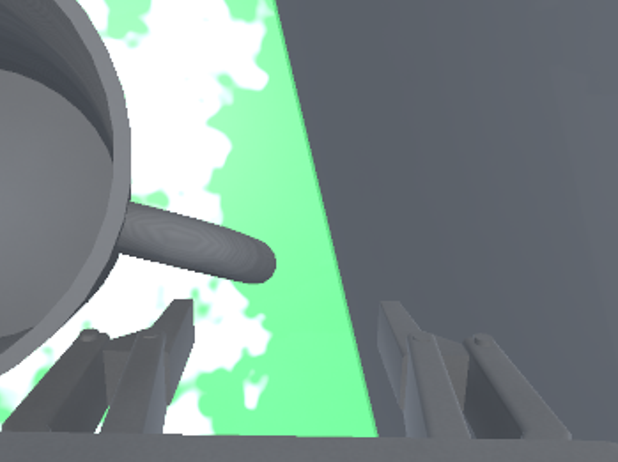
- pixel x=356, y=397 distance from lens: 19 centimetres
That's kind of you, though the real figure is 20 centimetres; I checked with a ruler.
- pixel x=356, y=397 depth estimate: 20 centimetres
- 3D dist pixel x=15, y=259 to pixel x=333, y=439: 13 centimetres
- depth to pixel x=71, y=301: 9 centimetres
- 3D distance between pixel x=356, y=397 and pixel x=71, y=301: 13 centimetres
